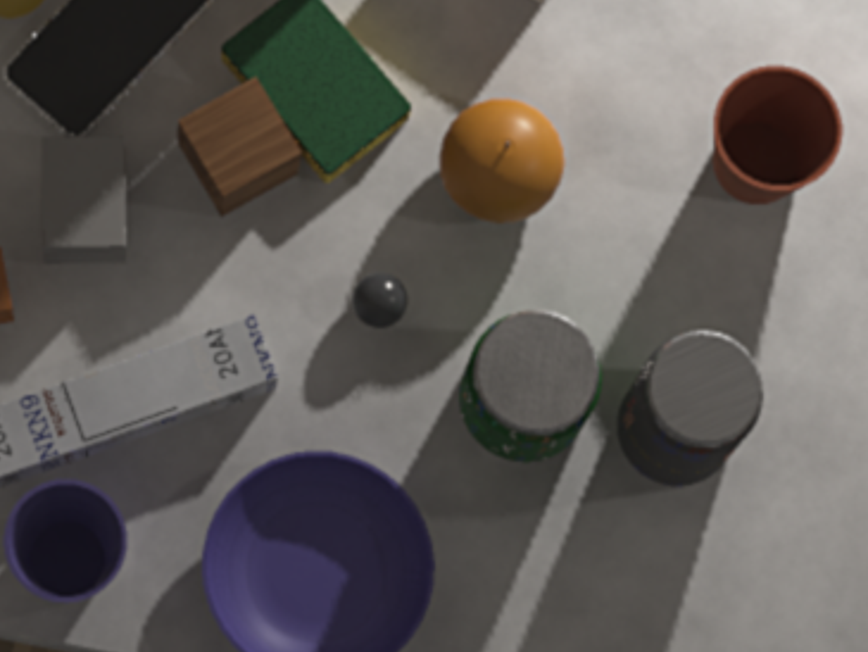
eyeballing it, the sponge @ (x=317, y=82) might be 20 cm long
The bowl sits 251 cm from the camera.
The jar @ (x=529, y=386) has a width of 8 cm.
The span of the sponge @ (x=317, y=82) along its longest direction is 11 cm.
